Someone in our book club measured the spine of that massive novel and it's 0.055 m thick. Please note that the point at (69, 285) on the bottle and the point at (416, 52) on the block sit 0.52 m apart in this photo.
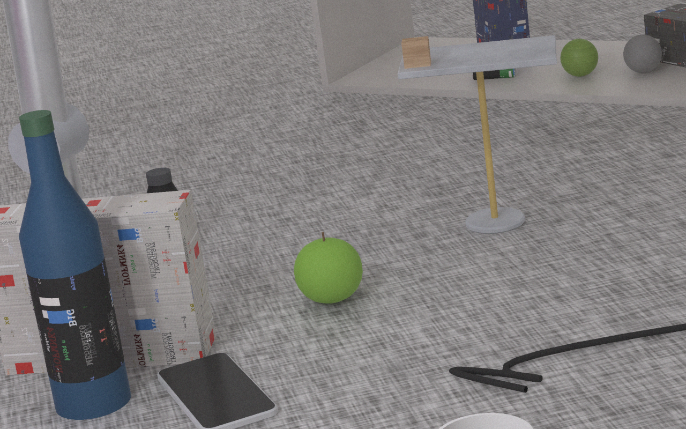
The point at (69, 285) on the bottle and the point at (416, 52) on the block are 0.52 m apart.
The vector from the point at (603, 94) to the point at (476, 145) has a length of 0.23 m.
